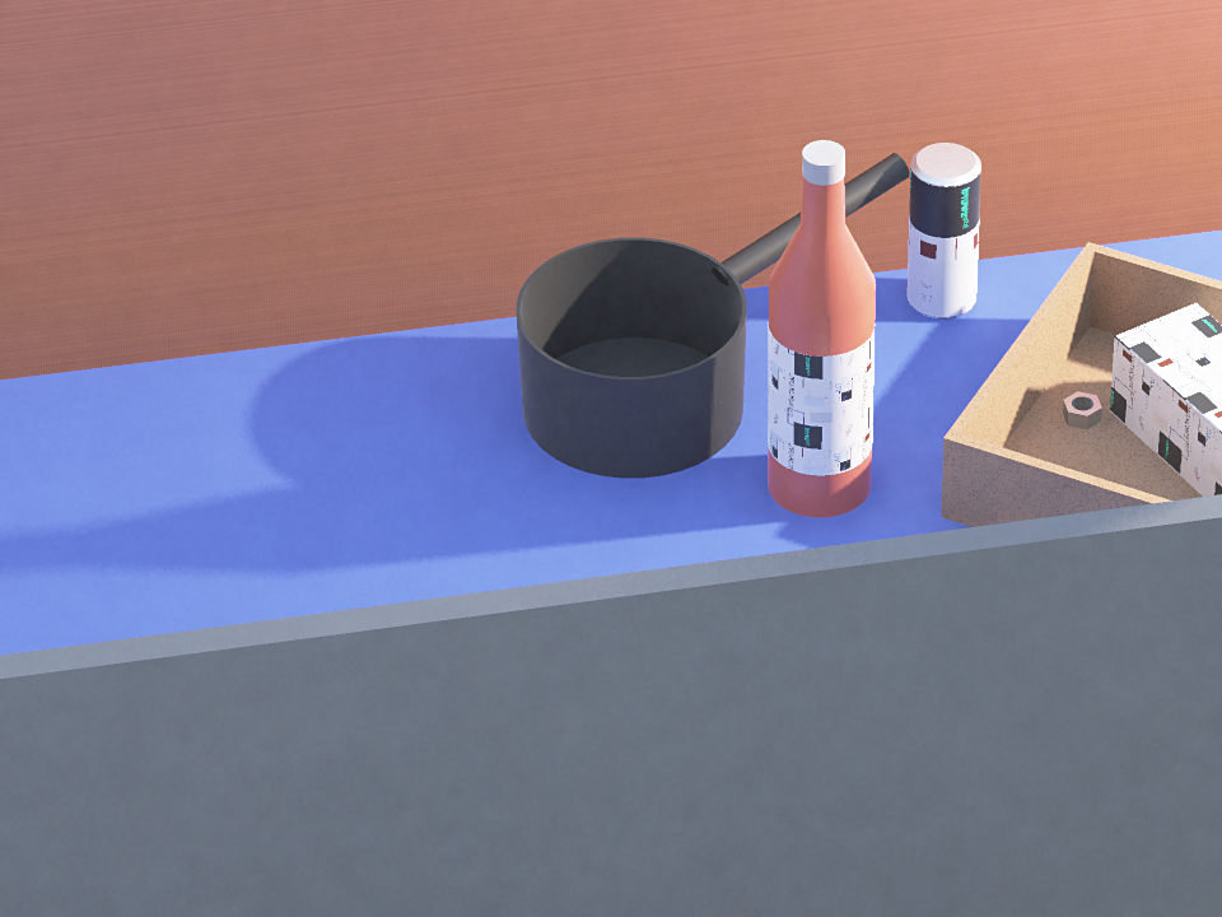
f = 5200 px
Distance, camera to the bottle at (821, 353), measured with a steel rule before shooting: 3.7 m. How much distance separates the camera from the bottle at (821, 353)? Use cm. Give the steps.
Depth: about 370.0 cm (from the question)
No estimate is needed, so the answer is 370.0 cm.
